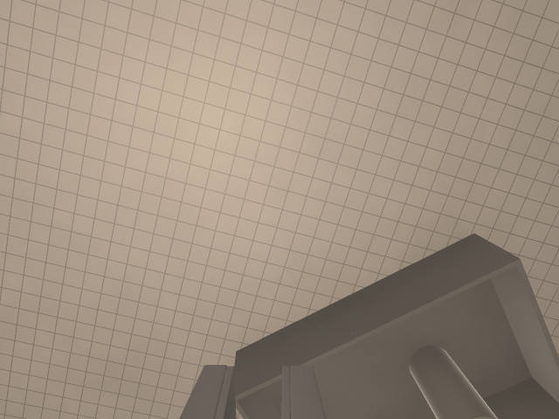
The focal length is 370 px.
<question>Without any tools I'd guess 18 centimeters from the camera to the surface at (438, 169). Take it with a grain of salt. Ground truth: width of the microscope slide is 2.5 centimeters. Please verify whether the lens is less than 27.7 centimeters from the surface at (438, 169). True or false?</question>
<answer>true</answer>
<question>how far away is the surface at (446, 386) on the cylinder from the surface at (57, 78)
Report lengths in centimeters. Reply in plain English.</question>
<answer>The distance is about 26.5 centimeters.</answer>
